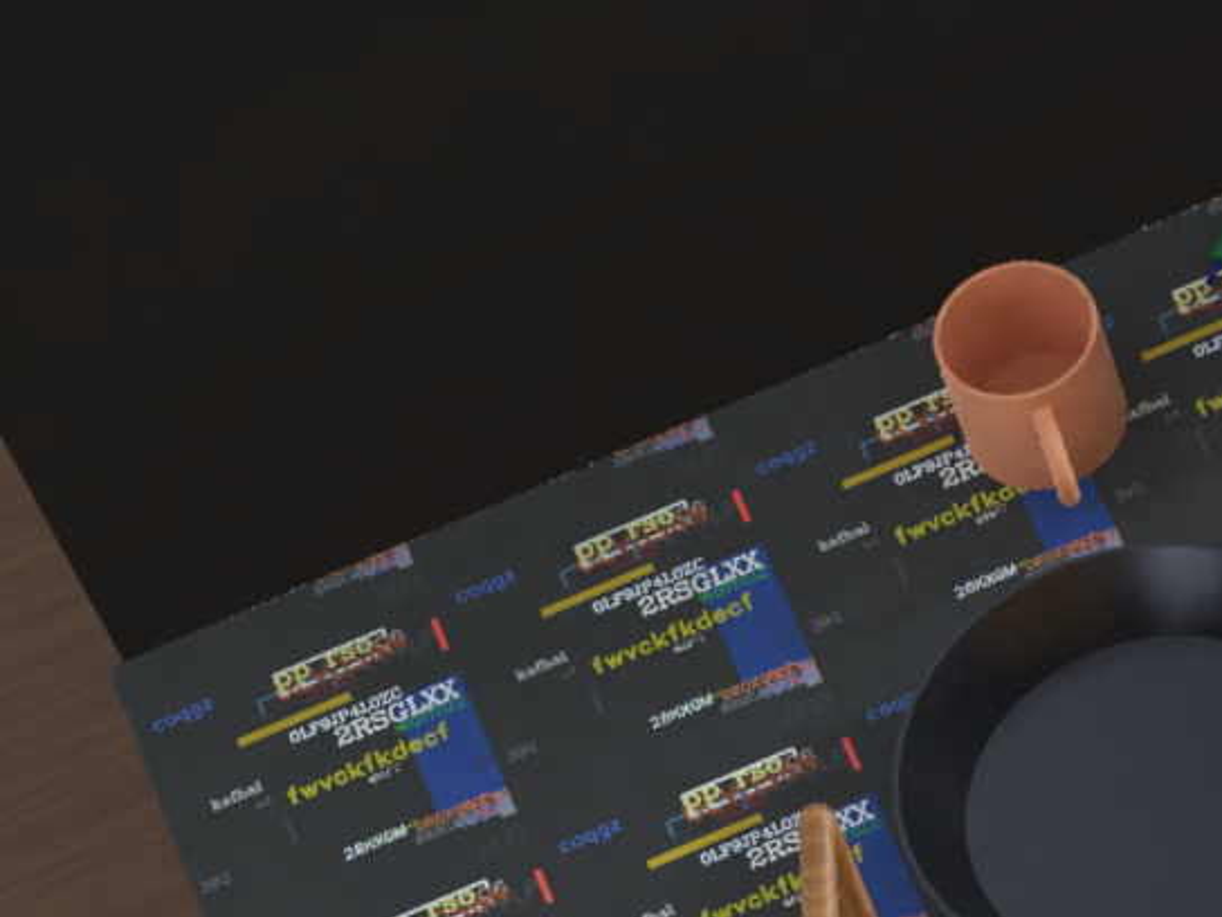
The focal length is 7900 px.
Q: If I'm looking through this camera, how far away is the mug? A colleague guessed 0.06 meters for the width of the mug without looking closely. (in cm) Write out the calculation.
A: Real size ≈ 7.8 cm
Edges: (957, 412), (1110, 358)
Size in pixels = √((1110 − 957)² + (412 − 358)²) = 162 px
Depth = focal length × real size ÷ size in pixels = 7900 × 7.8 ÷ 162 = 380.4 cm
